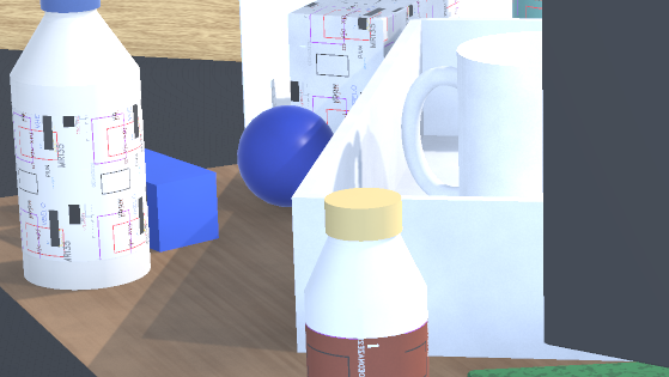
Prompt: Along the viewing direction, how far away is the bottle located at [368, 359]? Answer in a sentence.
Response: It's about 95 centimetres away.

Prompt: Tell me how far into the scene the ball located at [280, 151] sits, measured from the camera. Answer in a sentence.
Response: I'd estimate 136 centimetres.

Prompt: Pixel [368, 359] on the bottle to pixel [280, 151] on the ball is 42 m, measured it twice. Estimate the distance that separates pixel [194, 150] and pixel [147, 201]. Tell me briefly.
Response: About 267 centimetres.

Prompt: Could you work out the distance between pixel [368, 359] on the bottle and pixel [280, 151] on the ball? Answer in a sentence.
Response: Roughly 42 centimetres. The 42 m figure must have the wrong number or unit.

